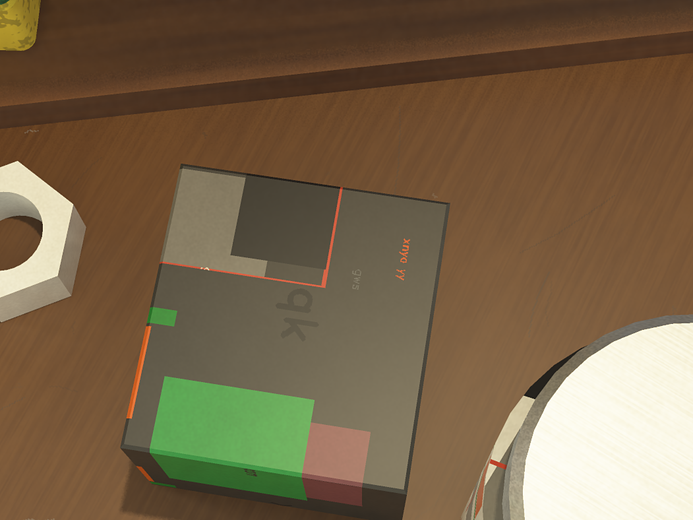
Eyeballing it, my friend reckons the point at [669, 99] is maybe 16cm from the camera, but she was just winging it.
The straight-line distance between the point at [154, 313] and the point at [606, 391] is 11.2cm.
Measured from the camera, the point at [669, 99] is 36.9cm away.
